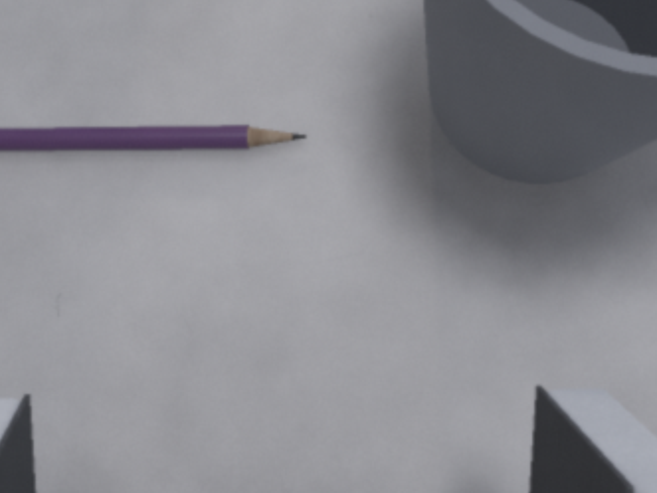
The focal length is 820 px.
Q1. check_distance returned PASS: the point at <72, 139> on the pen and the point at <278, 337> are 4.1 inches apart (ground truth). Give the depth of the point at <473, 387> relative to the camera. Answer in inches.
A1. It's 11.1 inches away.

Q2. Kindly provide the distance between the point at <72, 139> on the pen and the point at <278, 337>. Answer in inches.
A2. No need to estimate: it's 4.1 inches.

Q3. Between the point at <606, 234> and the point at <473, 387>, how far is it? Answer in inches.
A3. I get 2.7 inches.

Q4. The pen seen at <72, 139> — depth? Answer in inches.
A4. It's 11.5 inches away.

